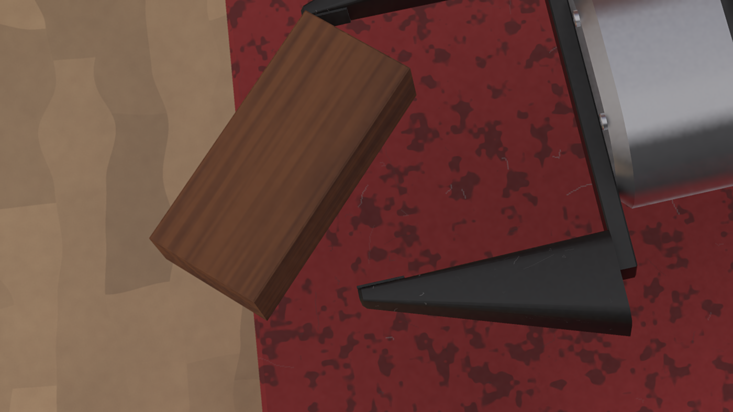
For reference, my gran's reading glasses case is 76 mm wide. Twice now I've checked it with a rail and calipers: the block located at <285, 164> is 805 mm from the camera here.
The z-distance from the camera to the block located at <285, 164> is 805 mm.
